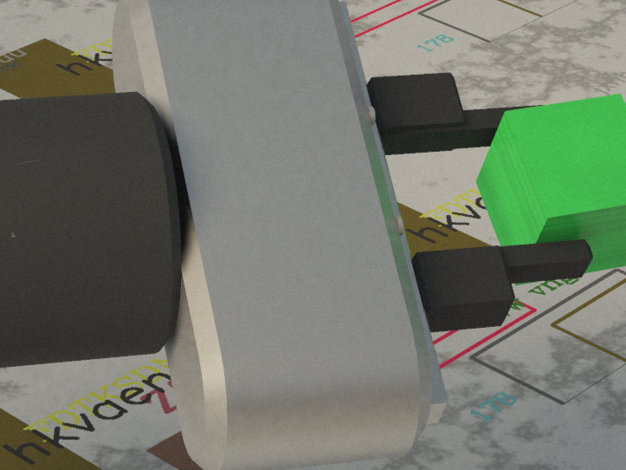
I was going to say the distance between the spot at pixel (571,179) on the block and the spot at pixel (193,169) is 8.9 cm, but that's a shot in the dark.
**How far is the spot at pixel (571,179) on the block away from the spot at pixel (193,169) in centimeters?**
10 cm.

